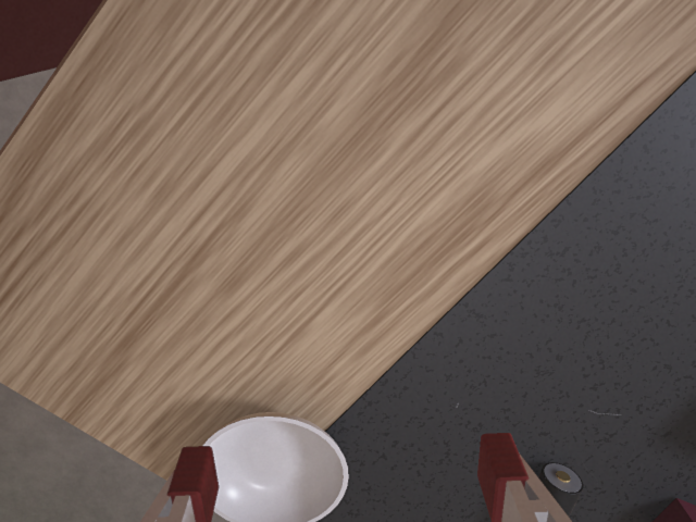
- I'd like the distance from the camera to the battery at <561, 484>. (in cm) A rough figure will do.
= 35
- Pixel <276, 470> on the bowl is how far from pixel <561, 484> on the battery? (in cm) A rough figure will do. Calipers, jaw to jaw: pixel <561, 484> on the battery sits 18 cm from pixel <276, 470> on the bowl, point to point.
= 18
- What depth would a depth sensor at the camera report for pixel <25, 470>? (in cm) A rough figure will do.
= 151
